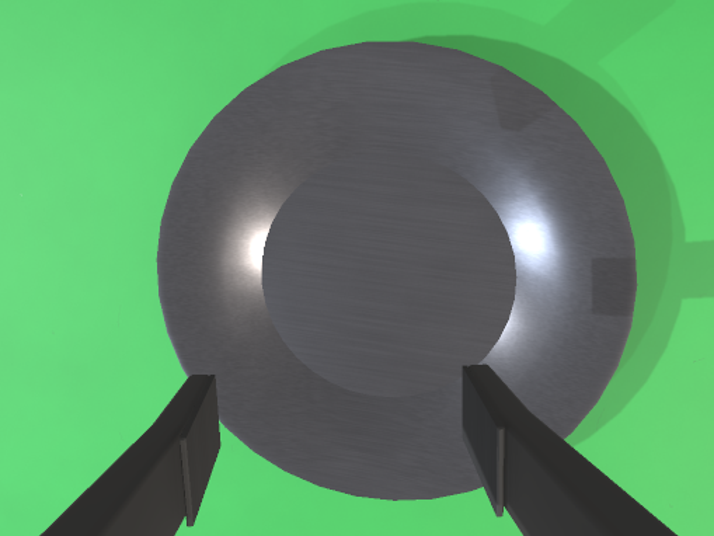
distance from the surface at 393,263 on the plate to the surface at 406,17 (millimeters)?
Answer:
I'd say 85 mm.
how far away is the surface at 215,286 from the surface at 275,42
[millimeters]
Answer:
They're about 91 mm apart.
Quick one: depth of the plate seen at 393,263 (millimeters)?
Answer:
Depth: 237 mm.
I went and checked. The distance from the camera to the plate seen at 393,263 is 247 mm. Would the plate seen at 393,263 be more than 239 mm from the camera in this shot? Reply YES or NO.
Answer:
YES
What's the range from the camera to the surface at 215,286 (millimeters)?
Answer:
The depth is 251 mm.
